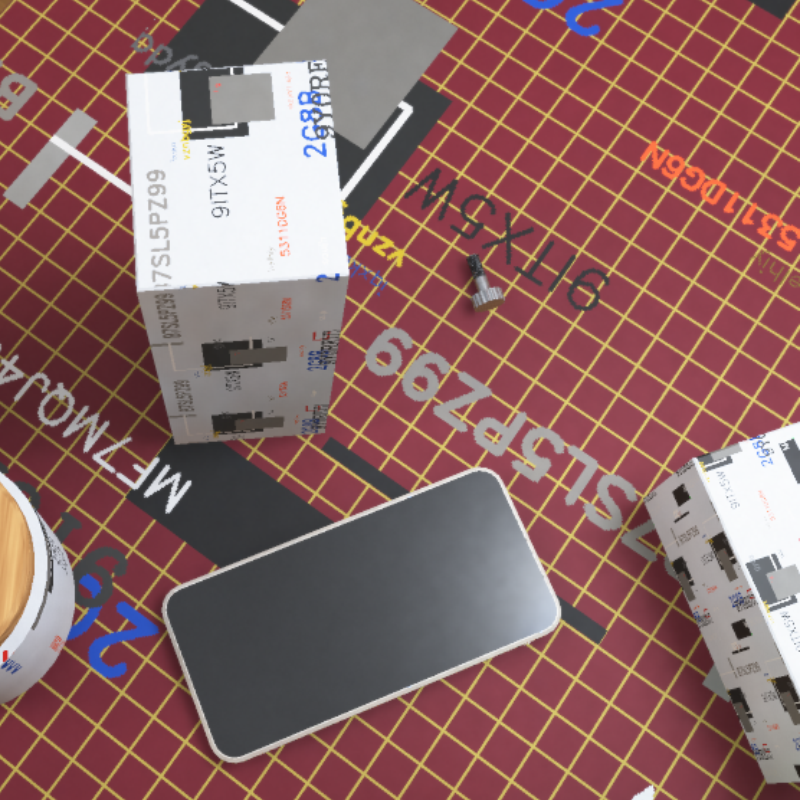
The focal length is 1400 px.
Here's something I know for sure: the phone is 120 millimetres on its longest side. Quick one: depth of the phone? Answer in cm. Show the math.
True size: about 12.0 cm (as stated)
Endpoints: (187, 683), (530, 540)
Apparent size = sqrt((530 - 187)^2 + (683 - 540)^2) = 372 px
Distance = focal length * true size / apparent size = 1400 * 12.0 / 372 = 45.2 cm
